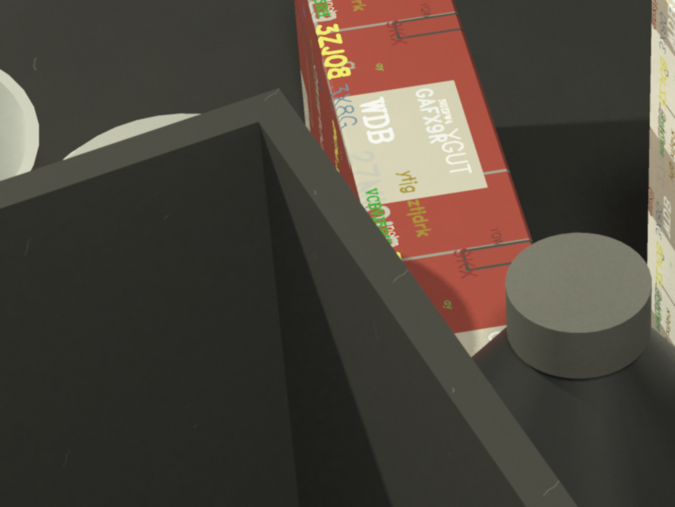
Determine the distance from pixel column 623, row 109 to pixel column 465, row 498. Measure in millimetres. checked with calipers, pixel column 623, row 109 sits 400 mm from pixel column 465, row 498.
400 mm
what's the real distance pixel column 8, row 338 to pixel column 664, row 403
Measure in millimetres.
157 mm
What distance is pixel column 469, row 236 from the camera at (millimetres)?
674 mm
